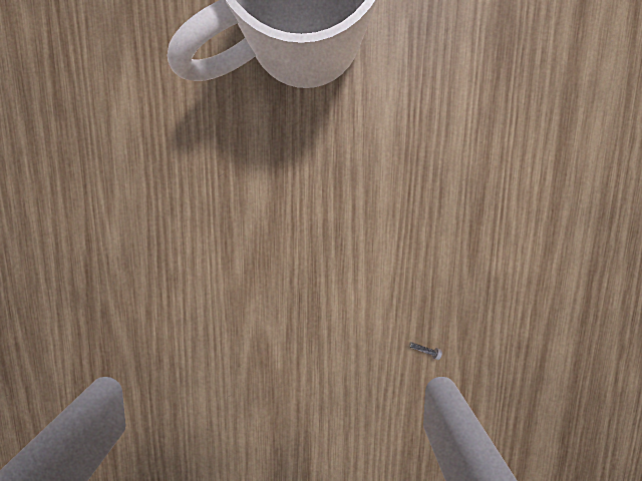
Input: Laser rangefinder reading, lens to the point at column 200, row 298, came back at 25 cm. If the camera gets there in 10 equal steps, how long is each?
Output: It works out to 2.5 cm.
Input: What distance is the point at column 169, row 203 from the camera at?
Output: The depth is 23.8 cm.
